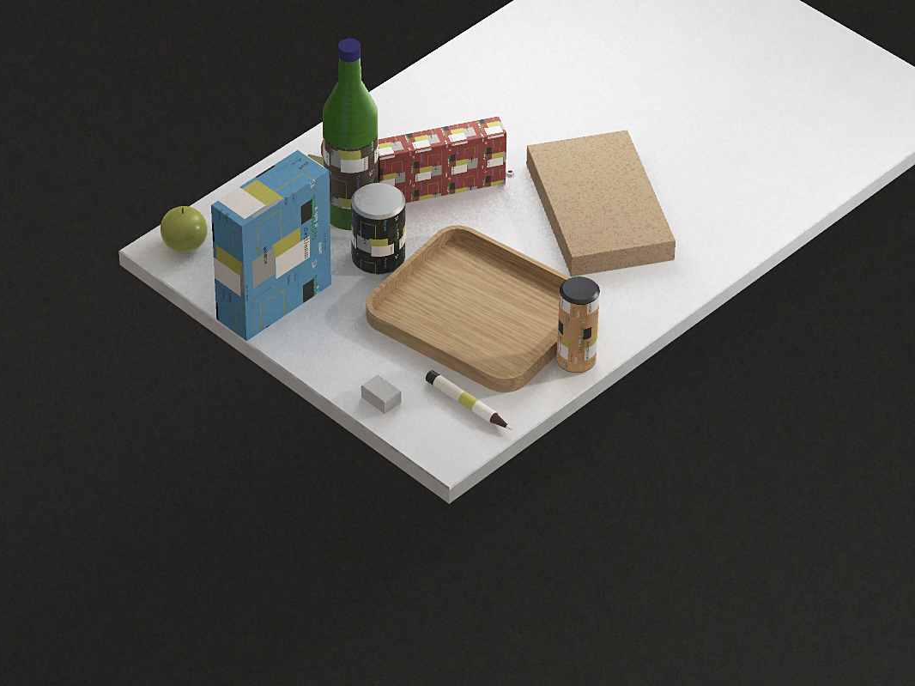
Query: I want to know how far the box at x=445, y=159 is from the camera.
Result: Around 487 cm.
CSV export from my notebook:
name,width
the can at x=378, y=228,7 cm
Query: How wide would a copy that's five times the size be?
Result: 35 cm.
